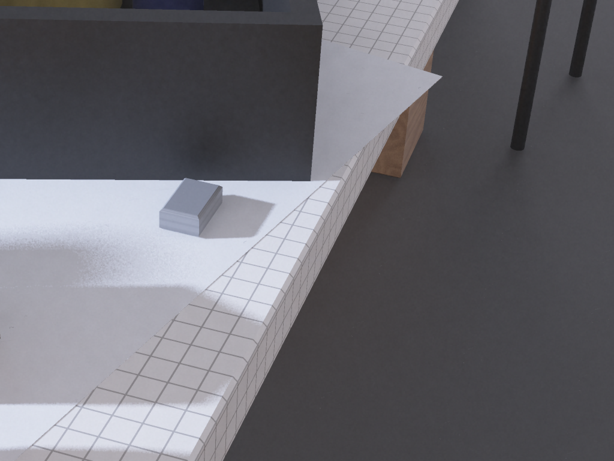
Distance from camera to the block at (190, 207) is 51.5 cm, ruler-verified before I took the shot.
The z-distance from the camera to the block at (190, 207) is 51.5 cm.
